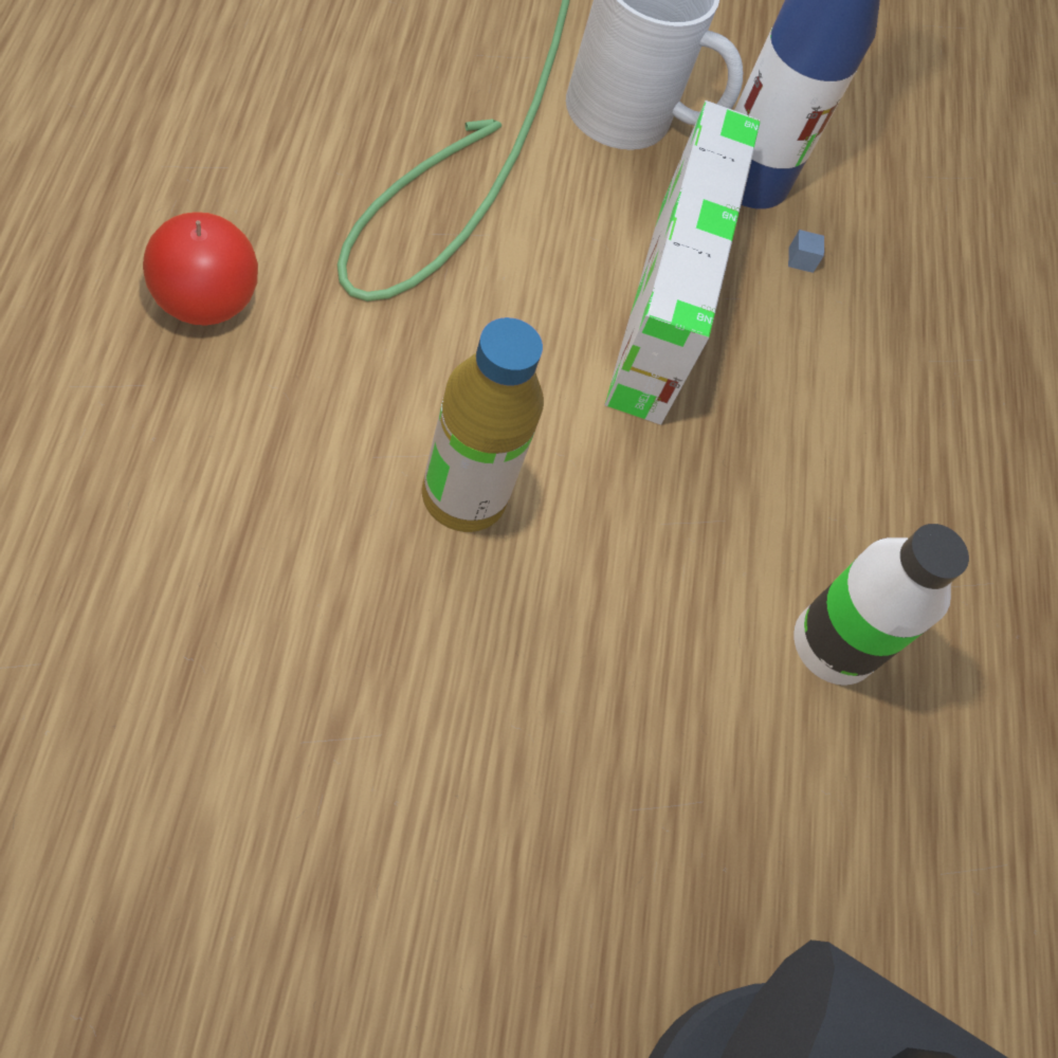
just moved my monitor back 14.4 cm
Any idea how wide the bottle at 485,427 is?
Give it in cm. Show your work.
Distance ≈ 59.5 cm
Endpoints: (440, 409), (531, 439)
Size in pixels = √((531 - 440)² + (439 - 409)²) = 96 px
Focal length ≈ 1190 px
Real size = distance · size in pixels / focal length = 59.5 · 96 / 1190 = 4.8 cm
